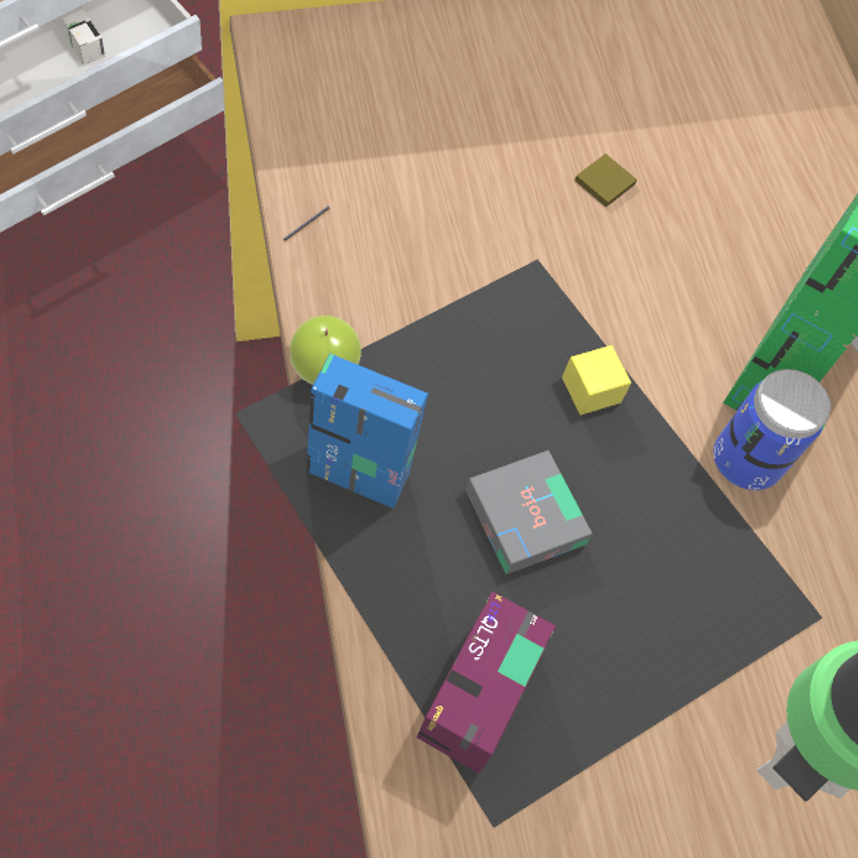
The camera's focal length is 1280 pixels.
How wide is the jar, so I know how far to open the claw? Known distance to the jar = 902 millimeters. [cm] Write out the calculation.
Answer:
Depth ≈ 90.2 cm (given)
Opposite edges: (743, 404), (800, 454)
Size in the image = √((800 − 743)² + (454 − 404)²) = 76 px
Real size = depth × size in the image ÷ focal length = 90.2 × 76 ÷ 1280 = 5.4 cm
